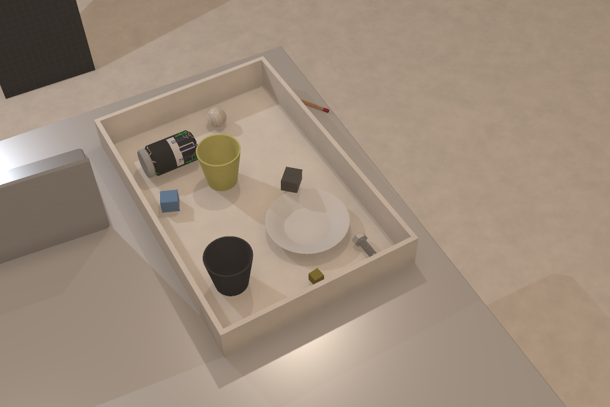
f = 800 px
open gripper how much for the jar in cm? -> 6 cm
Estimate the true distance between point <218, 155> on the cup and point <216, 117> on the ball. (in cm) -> 12 cm
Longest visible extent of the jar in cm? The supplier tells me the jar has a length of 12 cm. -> 12 cm
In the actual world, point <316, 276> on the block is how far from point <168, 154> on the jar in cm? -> 41 cm
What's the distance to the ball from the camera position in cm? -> 171 cm
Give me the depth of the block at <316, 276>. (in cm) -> 146 cm
